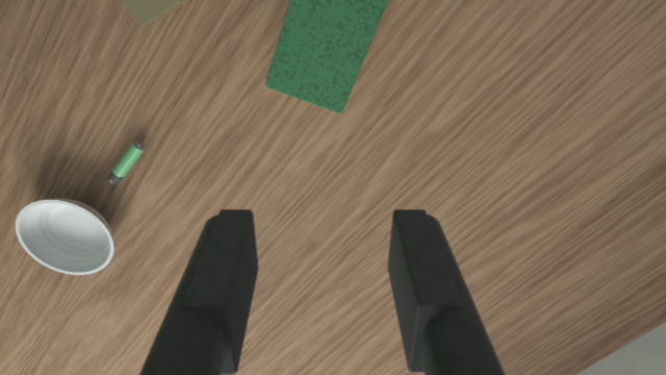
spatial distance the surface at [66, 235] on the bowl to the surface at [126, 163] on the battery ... 11 cm.
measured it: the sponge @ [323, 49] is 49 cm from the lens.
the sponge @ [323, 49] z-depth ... 49 cm.
